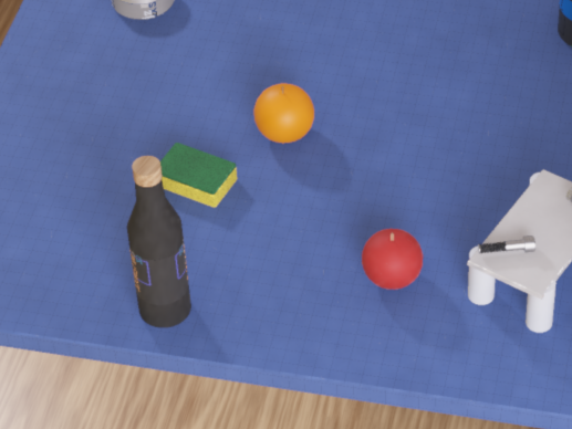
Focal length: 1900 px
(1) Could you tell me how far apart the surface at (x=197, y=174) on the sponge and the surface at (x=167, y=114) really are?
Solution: Looks like 0.15 metres.
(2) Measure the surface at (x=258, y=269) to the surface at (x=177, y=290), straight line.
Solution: I'd say 0.13 metres.
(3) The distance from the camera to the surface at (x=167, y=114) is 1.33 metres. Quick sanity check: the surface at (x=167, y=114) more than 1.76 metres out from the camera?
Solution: no
